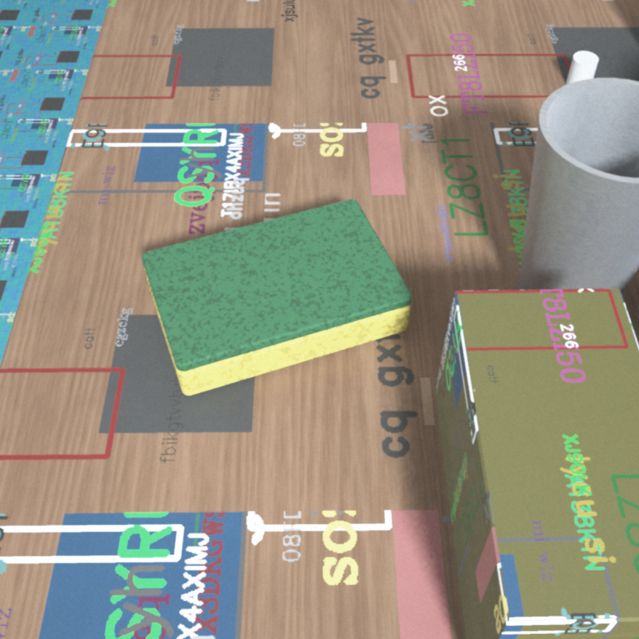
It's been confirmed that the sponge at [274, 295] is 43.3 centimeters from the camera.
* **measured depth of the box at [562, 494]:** 29.9 centimeters
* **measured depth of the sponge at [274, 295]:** 43.3 centimeters
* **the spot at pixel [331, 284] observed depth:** 43.7 centimeters
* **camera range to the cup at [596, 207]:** 37.5 centimeters
